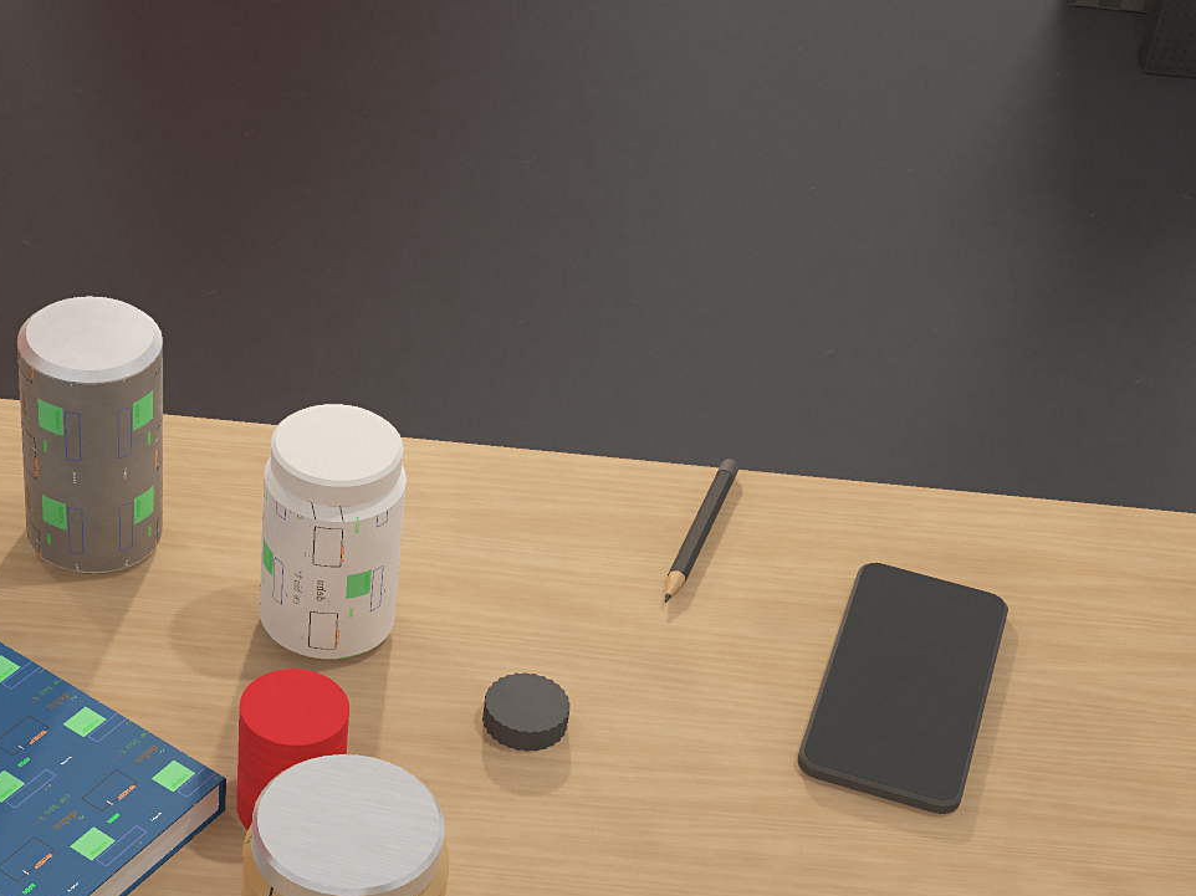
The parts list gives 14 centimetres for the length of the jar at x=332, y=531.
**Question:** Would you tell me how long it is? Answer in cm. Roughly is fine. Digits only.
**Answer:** 14

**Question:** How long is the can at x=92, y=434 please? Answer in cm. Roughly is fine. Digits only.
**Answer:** 16

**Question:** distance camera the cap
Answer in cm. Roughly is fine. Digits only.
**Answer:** 130

